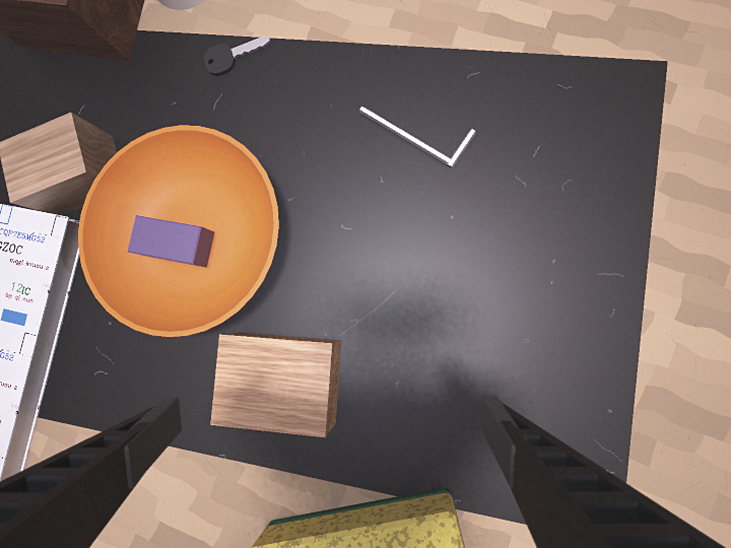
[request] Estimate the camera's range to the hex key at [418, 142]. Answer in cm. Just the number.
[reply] 25
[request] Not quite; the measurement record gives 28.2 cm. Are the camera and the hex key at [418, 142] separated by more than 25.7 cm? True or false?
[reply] True
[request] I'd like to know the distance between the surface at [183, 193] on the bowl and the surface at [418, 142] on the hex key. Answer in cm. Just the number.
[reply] 17.5
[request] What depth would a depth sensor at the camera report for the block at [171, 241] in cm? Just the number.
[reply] 27.5
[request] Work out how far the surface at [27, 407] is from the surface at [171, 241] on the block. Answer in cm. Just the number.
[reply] 16.6
